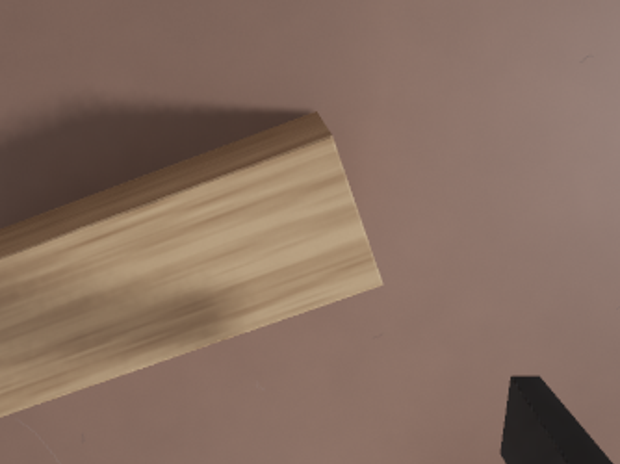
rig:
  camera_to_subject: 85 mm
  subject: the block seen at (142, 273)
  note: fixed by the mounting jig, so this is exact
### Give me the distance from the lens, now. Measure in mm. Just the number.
85

